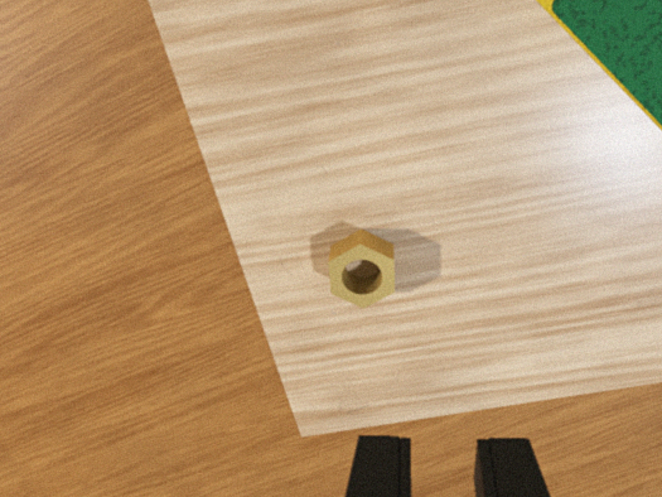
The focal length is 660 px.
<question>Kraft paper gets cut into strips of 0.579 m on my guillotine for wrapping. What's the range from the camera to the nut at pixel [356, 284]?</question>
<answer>0.34 m</answer>
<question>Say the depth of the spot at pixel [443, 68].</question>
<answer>0.292 m</answer>
